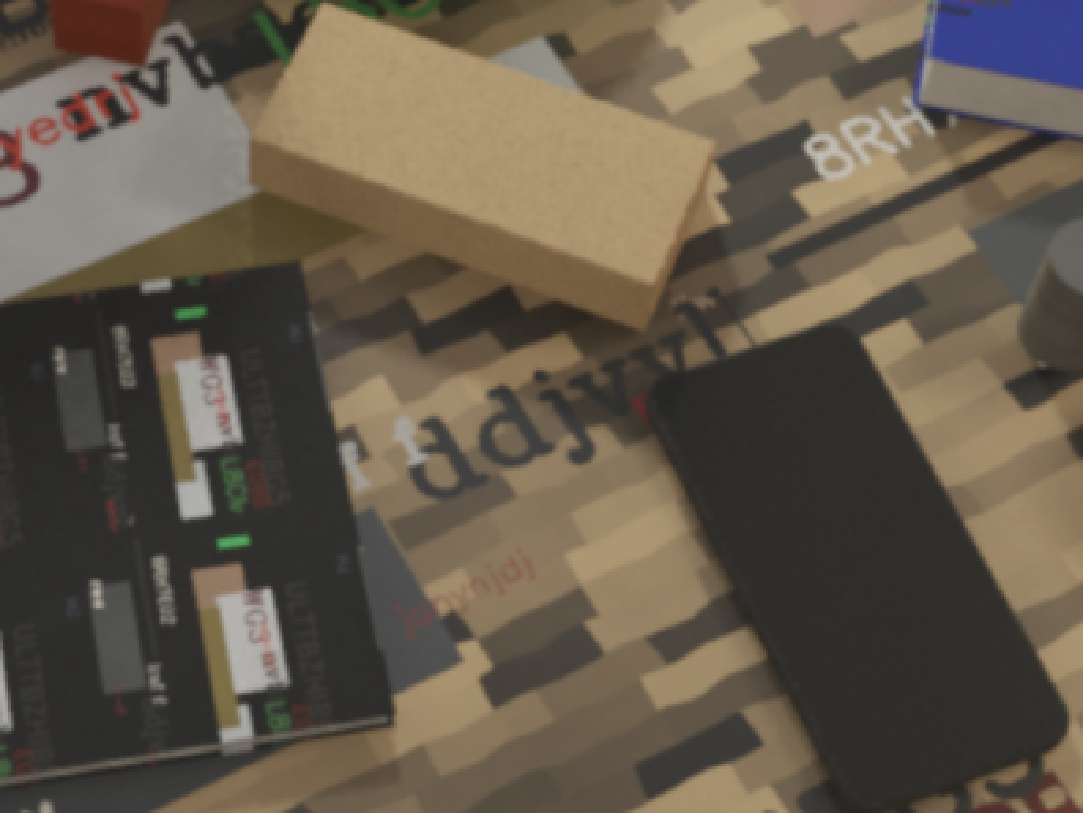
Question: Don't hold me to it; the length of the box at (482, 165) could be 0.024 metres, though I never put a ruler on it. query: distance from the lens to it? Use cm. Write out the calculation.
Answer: True size: about 14.3 cm
Opposite edges: (277, 87), (682, 237)
Apparent size = sqrt((682 - 277)^2 + (237 - 87)^2) = 432 px
Focal length: about 2870 px
Depth = focal length * true size / apparent size = 2870 * 14.3 / 432 = 95.0 cm
